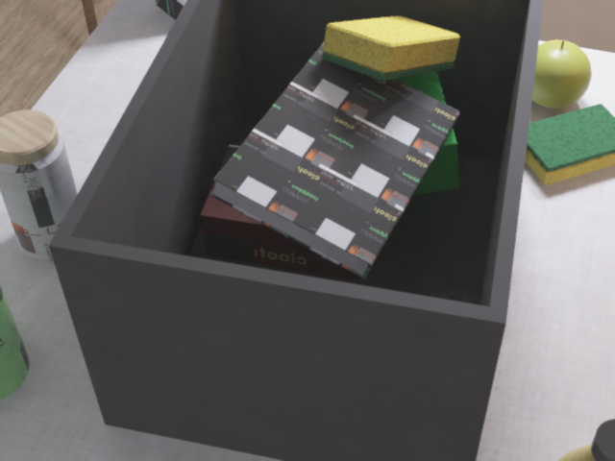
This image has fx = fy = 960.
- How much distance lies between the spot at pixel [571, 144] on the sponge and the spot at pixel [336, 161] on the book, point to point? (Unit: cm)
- 34.5 centimeters
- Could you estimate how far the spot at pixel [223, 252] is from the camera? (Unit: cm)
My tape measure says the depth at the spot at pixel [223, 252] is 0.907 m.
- 90.7 centimeters
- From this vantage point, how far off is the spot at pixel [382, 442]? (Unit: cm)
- 71.4 centimeters
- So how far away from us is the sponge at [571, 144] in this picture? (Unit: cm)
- 98.5 centimeters
